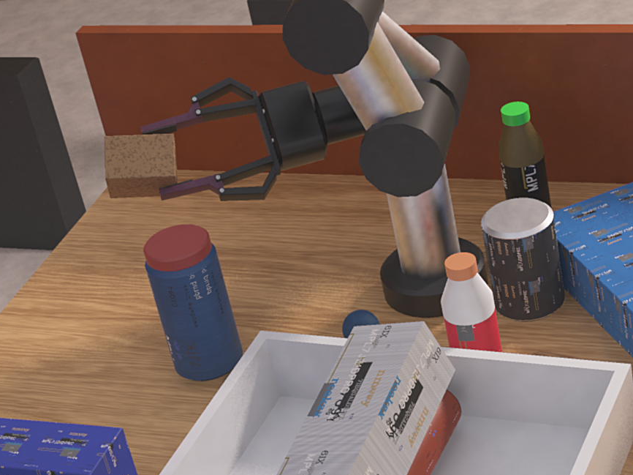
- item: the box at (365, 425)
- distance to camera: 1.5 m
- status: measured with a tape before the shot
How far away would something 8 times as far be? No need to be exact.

12 m

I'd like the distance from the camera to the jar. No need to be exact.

approx. 1.7 m

